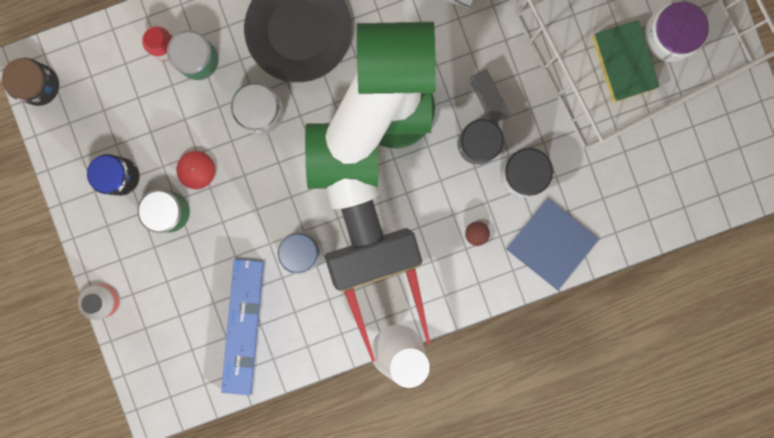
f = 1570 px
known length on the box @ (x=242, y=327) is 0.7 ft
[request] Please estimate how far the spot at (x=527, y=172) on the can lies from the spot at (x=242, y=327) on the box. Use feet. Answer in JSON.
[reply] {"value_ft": 1.7}
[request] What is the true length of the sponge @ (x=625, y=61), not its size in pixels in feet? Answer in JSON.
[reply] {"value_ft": 0.4}
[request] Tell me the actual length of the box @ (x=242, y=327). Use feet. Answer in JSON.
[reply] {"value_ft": 0.7}
